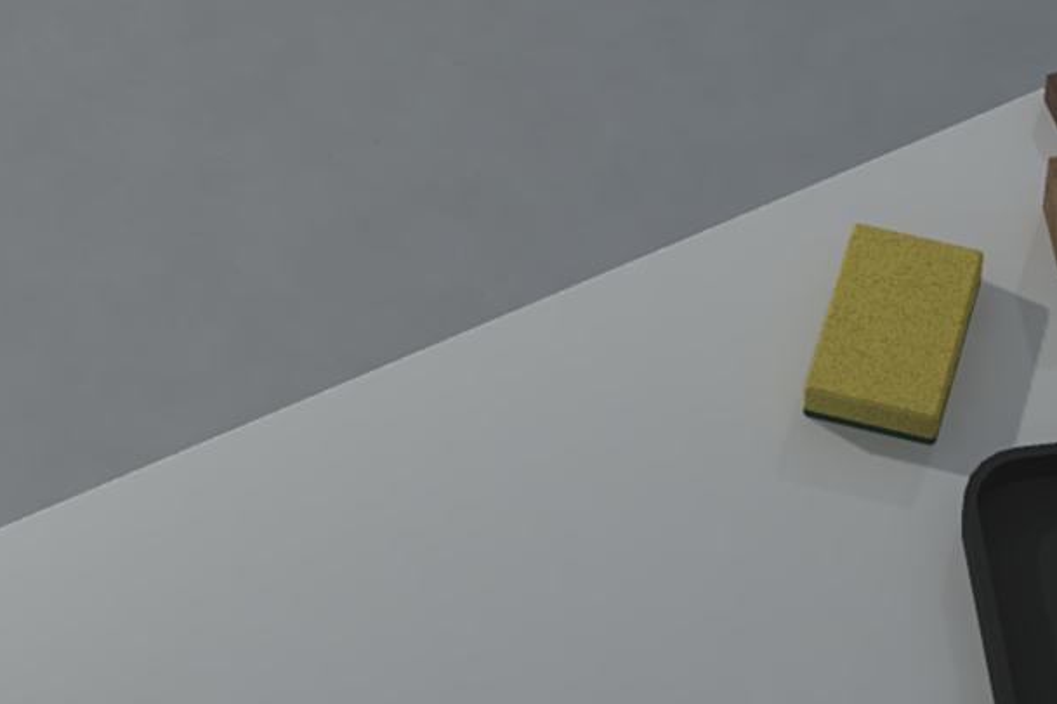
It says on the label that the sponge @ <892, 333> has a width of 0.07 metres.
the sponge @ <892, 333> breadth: 0.07 metres
